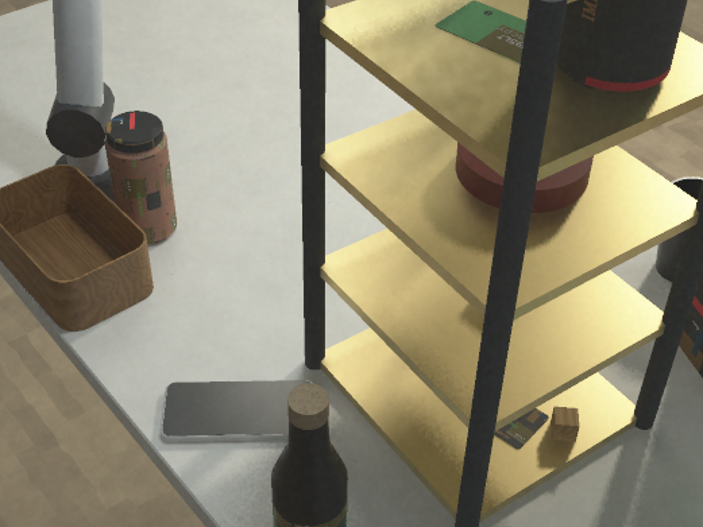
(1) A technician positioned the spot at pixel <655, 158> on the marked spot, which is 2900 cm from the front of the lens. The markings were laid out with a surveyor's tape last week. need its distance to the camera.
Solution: That 2900 cm doesn't fit this picture. I'd estimate 2928 mm.
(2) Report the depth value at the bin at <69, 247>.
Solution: Around 1239 mm
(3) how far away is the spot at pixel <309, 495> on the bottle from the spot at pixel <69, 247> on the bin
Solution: Around 549 mm
